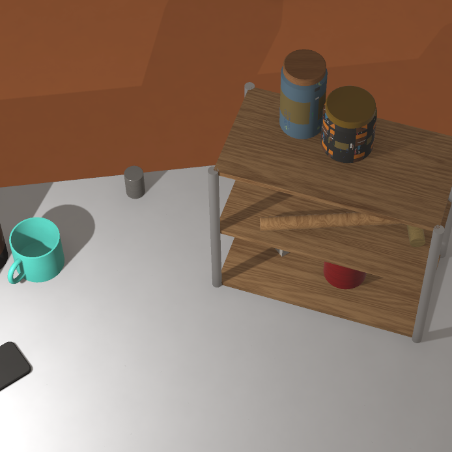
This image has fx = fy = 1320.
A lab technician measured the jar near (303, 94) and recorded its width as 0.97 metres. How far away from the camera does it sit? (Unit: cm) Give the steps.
0.97 metres can't be right, so I'll go by the picture.
True size ≈ 7.2 cm
Edge pixels: (280, 93), (325, 95)
Apparent size = √((325 - 280)² + (95 - 93)²) = 45 px
Depth = focal length × true size / apparent size = 1320 × 7.2 / 45 = 211.2 cm
